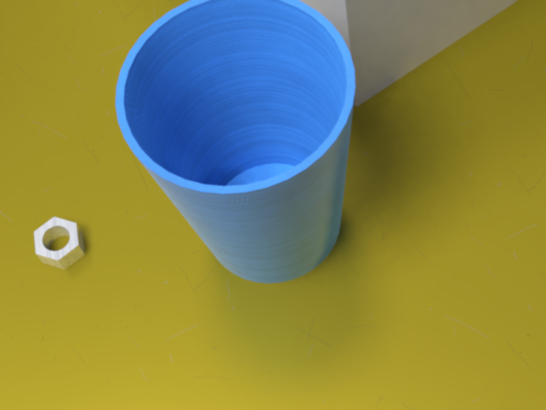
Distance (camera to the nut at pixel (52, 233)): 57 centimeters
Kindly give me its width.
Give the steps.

Depth = 57.0 cm (your figure)
Edges: (39, 258), (79, 227)
Size in pixels = sqrt((79 - 39)^2 + (258 - 227)^2) = 51 px
Focal length: about 1090 px
Physical size = depth * size in pixels / focal length = 57.0 * 51 / 1090 = 2.7 cm
